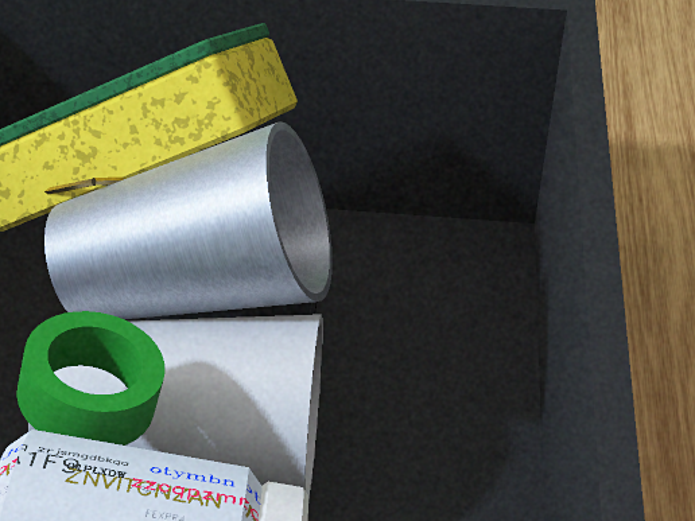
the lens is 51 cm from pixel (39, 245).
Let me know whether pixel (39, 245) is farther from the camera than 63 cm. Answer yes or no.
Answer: no
